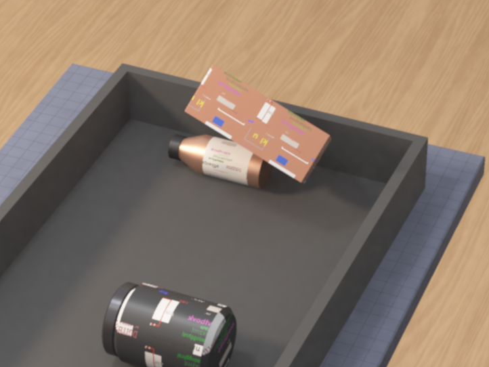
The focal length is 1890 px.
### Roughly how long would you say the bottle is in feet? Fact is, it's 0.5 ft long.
0.5

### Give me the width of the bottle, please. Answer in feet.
0.2

